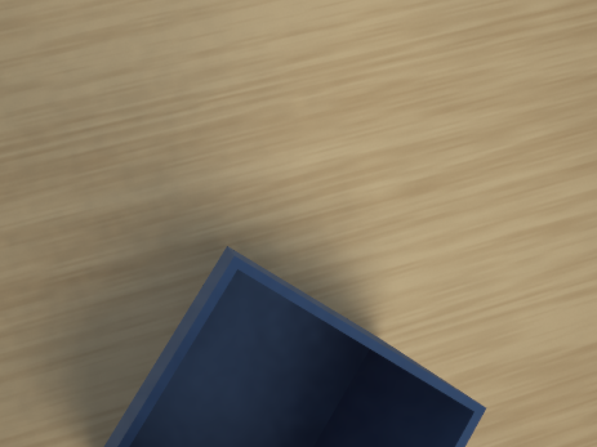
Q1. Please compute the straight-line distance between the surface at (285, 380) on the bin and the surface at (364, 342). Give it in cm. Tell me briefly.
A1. Approximately 9.1 cm.

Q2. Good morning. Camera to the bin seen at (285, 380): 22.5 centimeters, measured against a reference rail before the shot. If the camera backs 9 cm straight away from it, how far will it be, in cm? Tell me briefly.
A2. It works out to 31.5 cm.

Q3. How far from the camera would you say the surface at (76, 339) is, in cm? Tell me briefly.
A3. It's 21.4 cm away.

